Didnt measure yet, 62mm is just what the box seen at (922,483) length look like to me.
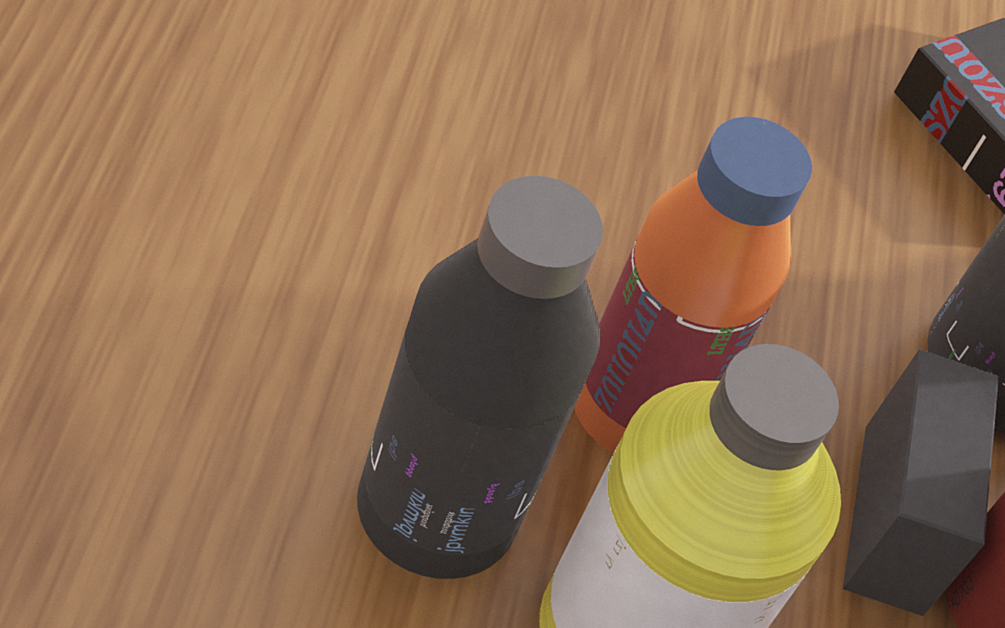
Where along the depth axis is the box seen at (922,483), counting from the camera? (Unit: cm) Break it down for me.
Real span ≈ 8.2 cm
Endpoints: (907, 610), (943, 357)
Apparent span = √((943 − 907)² + (610 − 357)²) = 256 px
Focal length ≈ 1820 px
Depth = focal length × real span ÷ apparent span = 1820 × 8.2 ÷ 256 = 58.3 cm
